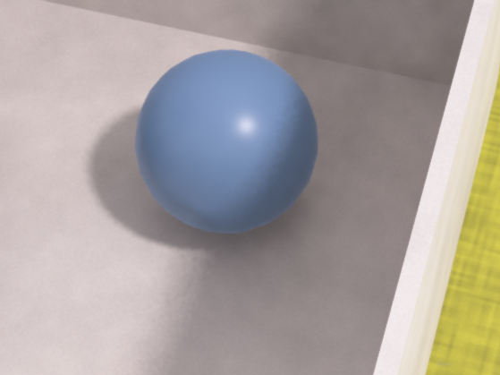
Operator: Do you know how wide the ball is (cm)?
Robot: 6.5 cm
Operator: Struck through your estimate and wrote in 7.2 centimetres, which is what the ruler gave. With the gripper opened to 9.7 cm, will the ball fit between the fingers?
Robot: Yes
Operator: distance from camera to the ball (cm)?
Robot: 58.9 cm
